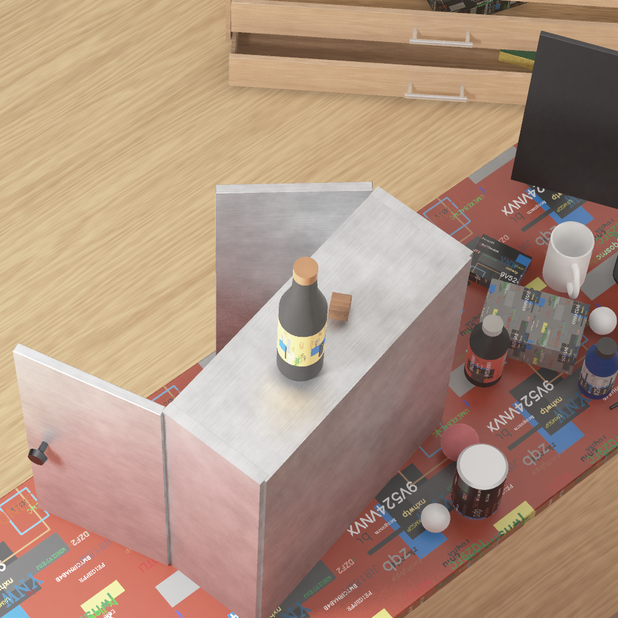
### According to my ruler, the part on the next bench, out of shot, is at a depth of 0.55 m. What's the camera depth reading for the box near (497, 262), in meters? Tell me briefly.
Estimated at 3.49 m.

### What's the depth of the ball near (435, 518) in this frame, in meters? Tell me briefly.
I'd say 3.26 m.

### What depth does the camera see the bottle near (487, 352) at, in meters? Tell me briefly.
I'd estimate 3.32 m.

